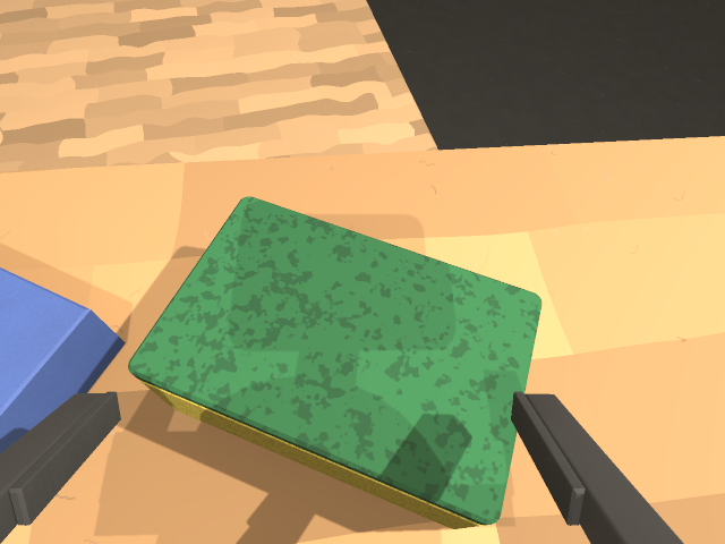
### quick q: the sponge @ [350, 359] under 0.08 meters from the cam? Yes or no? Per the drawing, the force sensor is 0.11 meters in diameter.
No

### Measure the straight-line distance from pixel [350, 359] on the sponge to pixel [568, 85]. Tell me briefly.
The 3D distance between pixel [350, 359] on the sponge and pixel [568, 85] comes to 1.788 meters.

